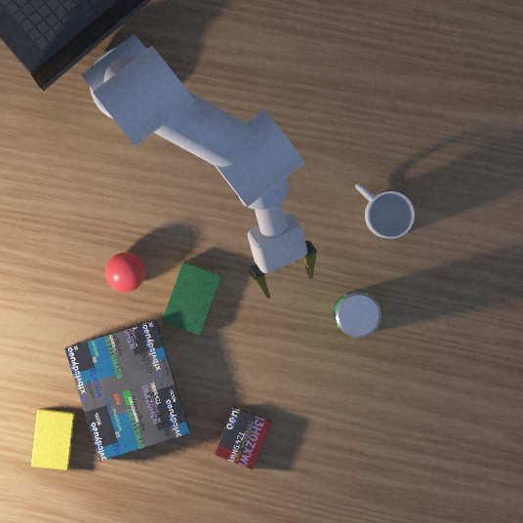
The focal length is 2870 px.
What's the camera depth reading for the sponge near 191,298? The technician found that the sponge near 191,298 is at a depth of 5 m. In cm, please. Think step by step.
Depth = 500.0 cm (from the question)
No estimate is needed, so the answer is 500.0 cm.
